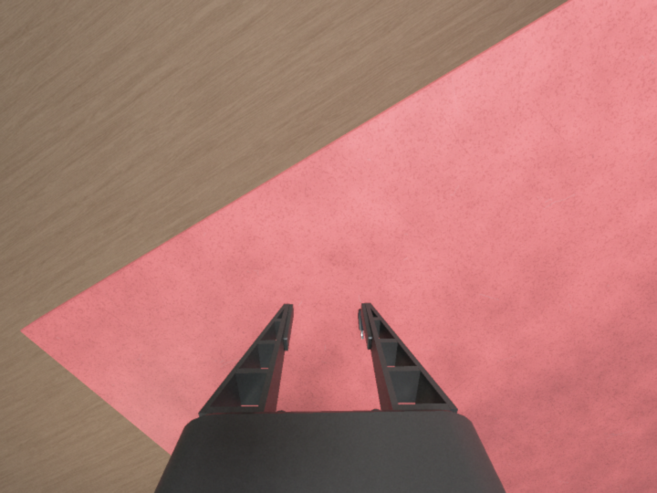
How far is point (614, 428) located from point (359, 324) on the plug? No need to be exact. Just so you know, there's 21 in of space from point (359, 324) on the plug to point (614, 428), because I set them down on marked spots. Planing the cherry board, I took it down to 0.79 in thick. 21 in
